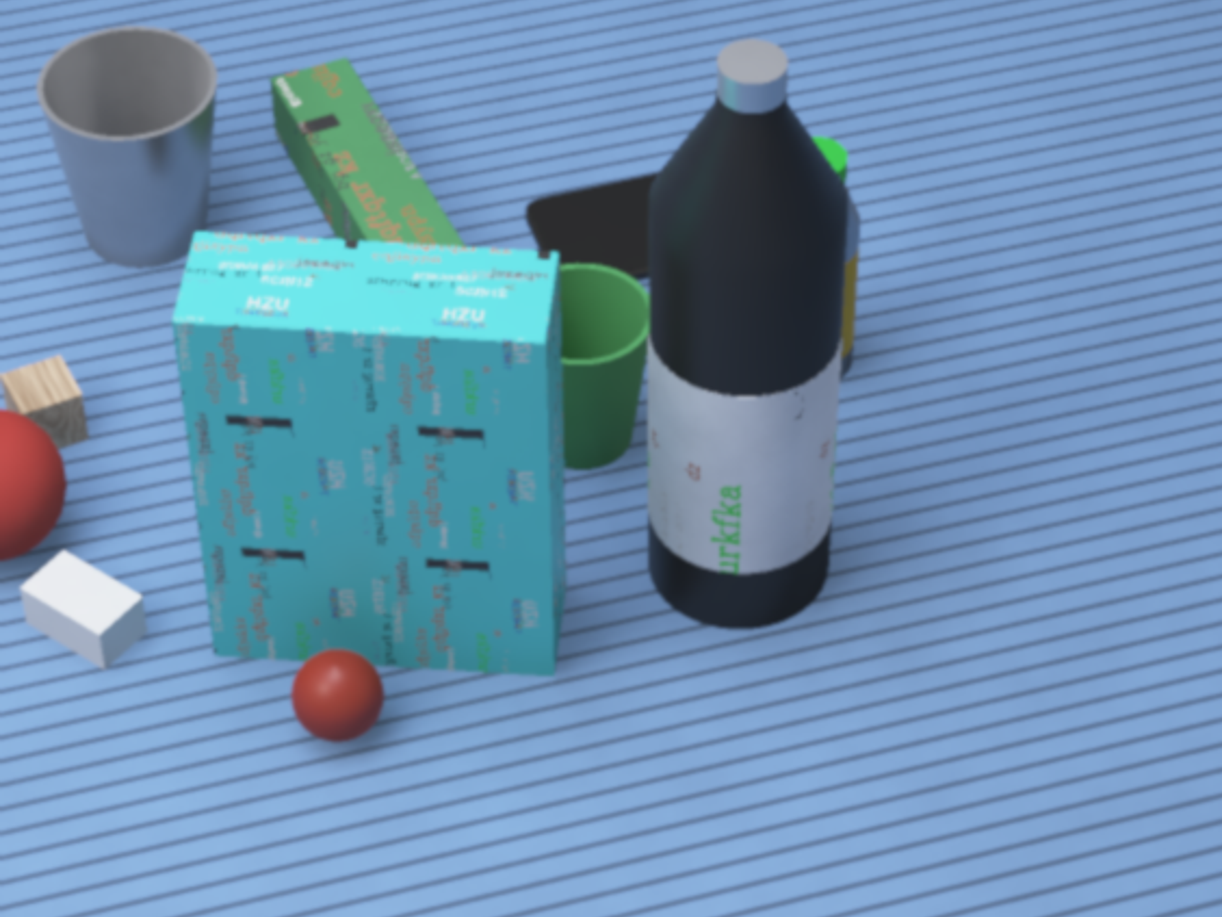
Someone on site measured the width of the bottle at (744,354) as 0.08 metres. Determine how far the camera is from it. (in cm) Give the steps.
True size ≈ 8.0 cm (as stated)
Edge pixels: (648, 334), (841, 334)
Size in the image = 841 − 648 = 193 px
Focal length ≈ 3600 px
Distance = focal length × true size / size in the image = 3600 × 8.0 / 193 = 149.2 cm
